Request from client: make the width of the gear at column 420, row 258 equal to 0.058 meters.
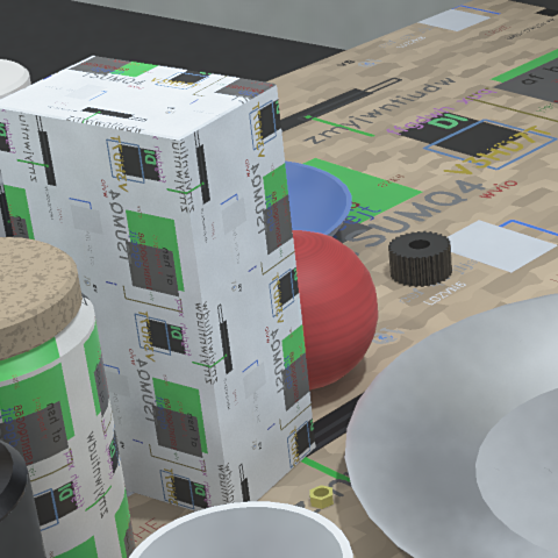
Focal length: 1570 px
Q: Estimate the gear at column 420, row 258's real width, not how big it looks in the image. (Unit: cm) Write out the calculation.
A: Depth ≈ 85.5 cm
Edges: (390, 259), (450, 259)
Size in pixels = 450 - 390 = 60 px
Real size = depth * size in pixels / focal length = 85.5 * 60 / 1570 = 3.3 cm
